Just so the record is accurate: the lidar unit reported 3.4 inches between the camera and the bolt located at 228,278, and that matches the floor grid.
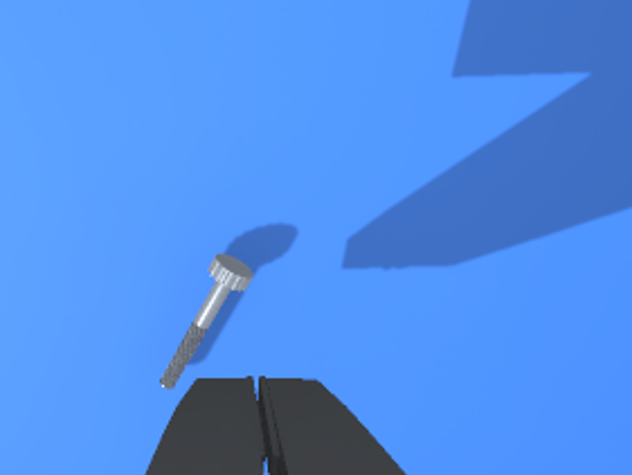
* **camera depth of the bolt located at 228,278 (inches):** 3.4
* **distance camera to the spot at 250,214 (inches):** 3.5
